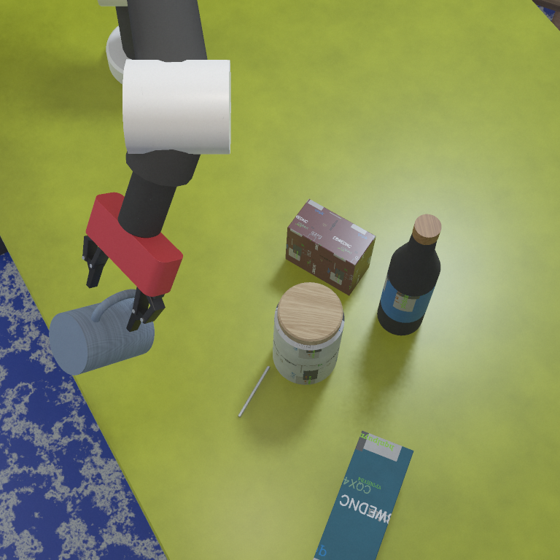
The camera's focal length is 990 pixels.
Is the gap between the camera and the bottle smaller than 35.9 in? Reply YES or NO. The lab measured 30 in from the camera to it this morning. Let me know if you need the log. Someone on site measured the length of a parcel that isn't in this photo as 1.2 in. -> YES
